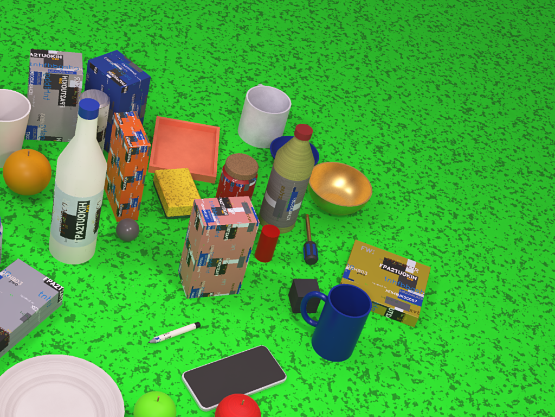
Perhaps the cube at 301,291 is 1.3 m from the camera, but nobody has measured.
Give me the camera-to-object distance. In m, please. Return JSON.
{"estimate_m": 1.64}
